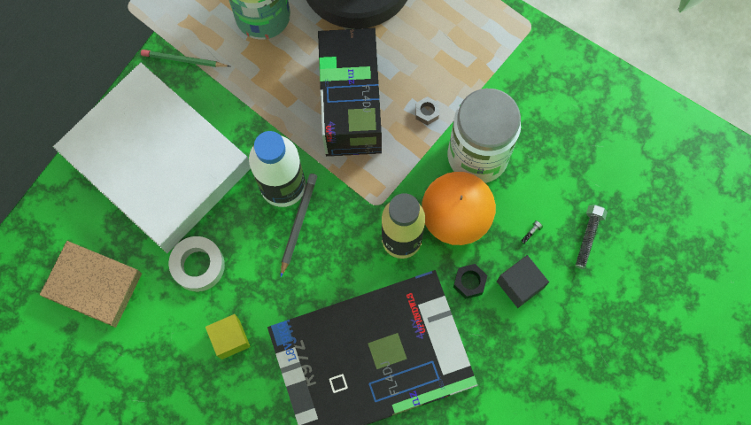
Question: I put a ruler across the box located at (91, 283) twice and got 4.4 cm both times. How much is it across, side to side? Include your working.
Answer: Physical size = 4.4 cm (given)
No estimate is needed, so the answer is 4.4 cm.
